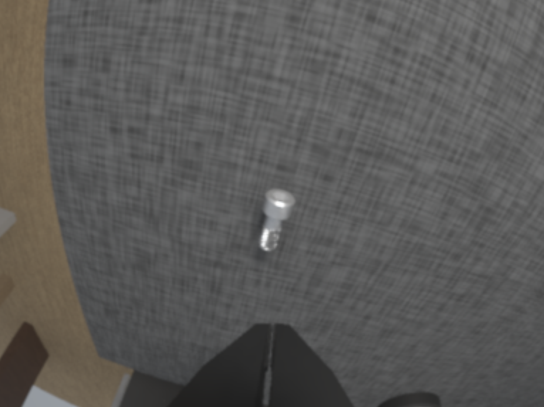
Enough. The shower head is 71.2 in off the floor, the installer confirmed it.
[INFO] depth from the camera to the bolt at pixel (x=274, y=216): 7.5 in
